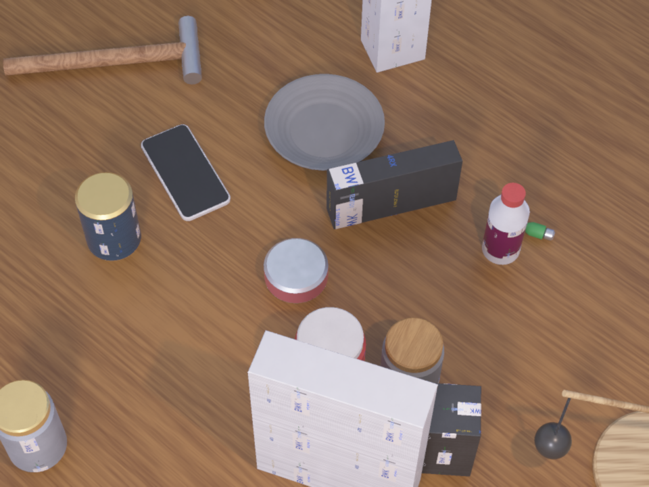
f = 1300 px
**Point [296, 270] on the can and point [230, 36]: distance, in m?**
Somewhere around 0.45 meters.

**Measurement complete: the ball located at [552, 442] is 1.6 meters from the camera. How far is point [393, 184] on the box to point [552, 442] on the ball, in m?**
0.46 meters

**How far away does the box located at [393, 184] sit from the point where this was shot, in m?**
The depth is 1.87 meters.

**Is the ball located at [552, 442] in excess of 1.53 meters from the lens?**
yep

